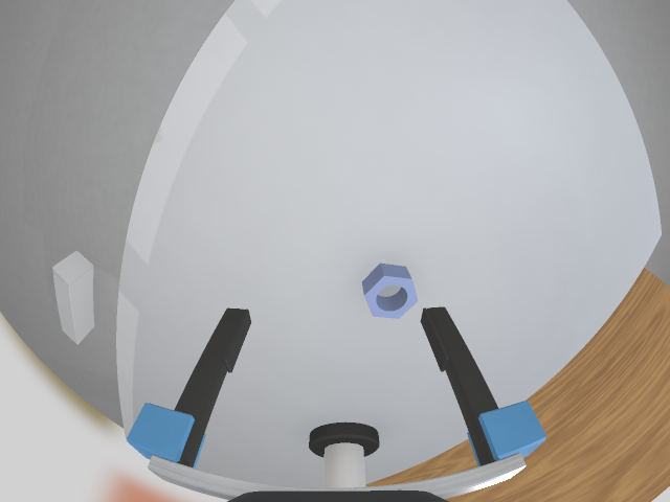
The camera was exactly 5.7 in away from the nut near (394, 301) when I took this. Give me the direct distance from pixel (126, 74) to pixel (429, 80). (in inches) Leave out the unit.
43.5
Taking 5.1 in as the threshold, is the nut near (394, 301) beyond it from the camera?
yes
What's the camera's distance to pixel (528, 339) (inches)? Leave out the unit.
6.8
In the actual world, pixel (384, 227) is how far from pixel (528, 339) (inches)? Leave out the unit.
6.7
